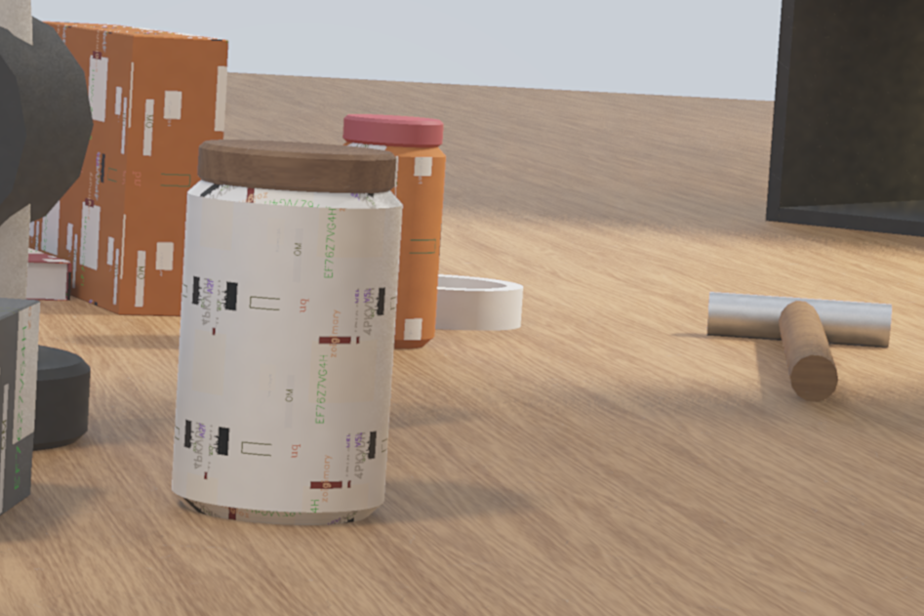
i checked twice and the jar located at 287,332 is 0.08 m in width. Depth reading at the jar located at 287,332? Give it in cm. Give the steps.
True span ≈ 8.0 cm (your figure)
Edge pixels: (181, 327), (393, 339)
Span in pixels = √((393 − 181)² + (339 − 327)²) = 212 px
Focal length ≈ 3520 px
Depth = focal length × true span / span in pixels = 3520 × 8.0 / 212 = 132.8 cm
